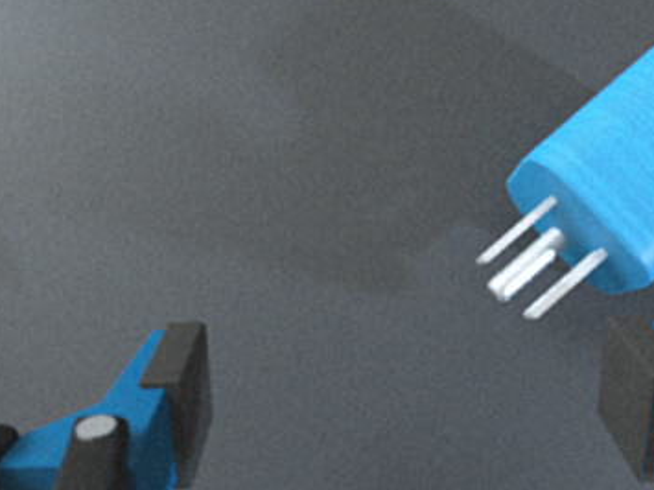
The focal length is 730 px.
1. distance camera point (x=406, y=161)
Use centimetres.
15.8
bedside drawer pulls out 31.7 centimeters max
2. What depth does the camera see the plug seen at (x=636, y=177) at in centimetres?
11.9
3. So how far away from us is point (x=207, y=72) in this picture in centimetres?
16.5
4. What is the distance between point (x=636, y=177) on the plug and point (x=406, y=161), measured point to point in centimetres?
5.2
